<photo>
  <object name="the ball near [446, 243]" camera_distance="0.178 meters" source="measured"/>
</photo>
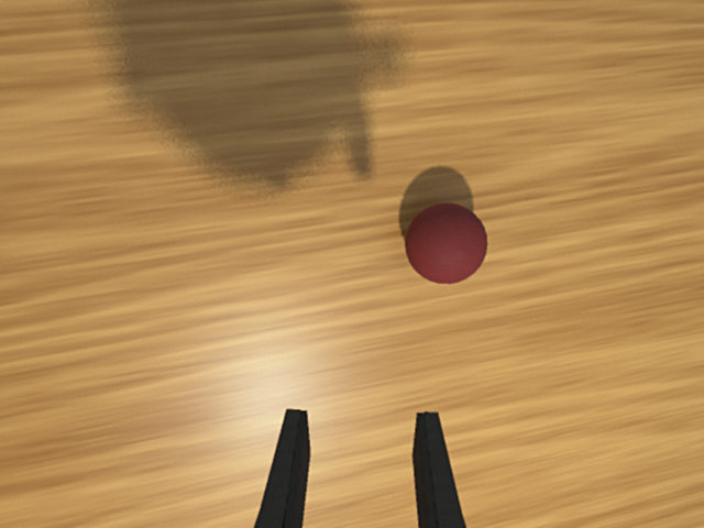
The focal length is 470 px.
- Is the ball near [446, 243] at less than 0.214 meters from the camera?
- yes
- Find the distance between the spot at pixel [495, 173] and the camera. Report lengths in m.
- 0.21 meters
